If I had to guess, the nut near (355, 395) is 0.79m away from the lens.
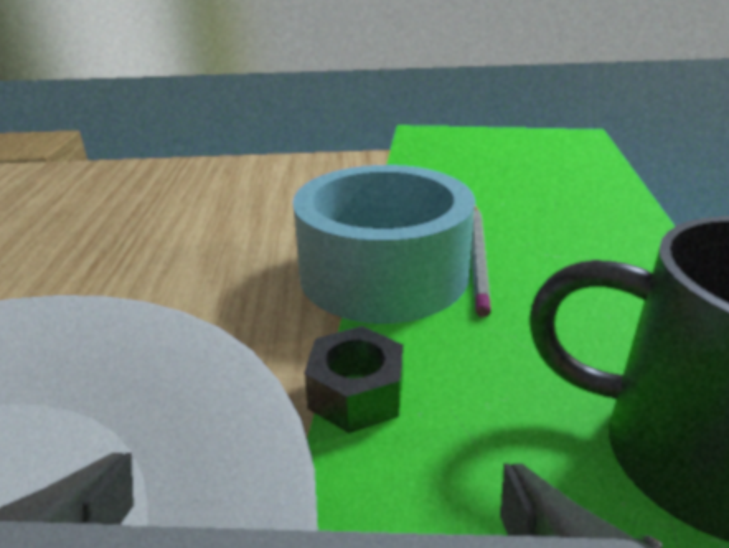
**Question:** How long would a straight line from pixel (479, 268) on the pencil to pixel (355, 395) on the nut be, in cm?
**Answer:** 13.2 cm

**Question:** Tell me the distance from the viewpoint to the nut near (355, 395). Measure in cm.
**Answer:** 21.5 cm

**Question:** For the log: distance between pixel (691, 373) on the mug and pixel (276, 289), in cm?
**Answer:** 21.1 cm

